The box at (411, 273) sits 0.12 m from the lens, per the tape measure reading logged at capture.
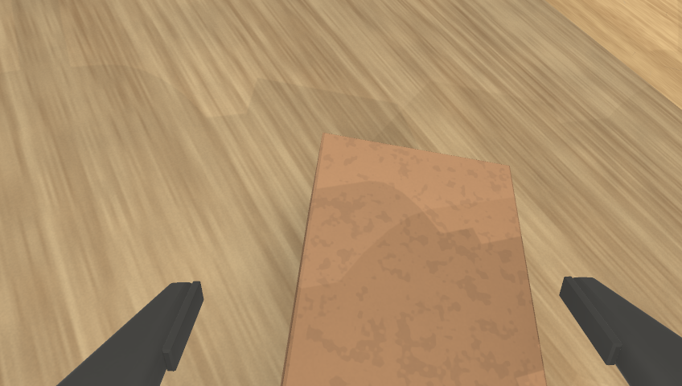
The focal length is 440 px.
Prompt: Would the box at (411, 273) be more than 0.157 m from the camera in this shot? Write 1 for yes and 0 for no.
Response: 0

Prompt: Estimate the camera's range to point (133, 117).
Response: 0.193 m

